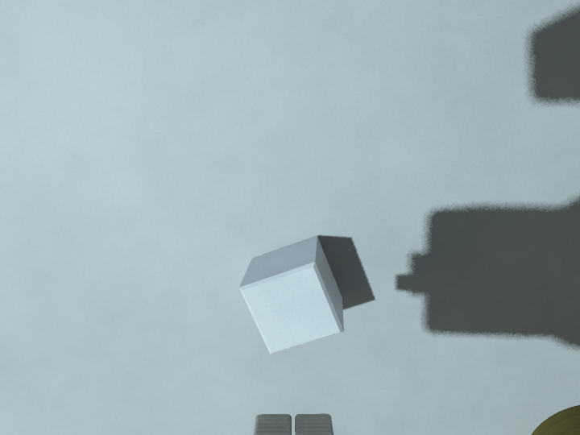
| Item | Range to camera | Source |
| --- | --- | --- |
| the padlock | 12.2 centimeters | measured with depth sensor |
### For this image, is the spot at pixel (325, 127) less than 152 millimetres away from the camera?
no

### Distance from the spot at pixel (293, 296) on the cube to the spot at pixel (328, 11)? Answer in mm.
111

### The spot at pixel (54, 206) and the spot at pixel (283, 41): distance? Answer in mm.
128

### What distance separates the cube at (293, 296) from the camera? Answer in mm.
176

